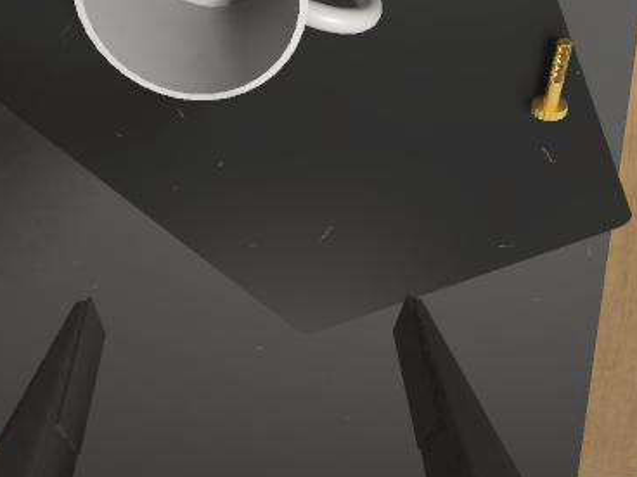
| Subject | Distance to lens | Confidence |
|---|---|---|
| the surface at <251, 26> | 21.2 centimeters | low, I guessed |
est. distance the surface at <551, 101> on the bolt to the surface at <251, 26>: 18.4 centimeters
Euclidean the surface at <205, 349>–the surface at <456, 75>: 37.8 centimeters
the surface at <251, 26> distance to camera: 23.2 centimeters
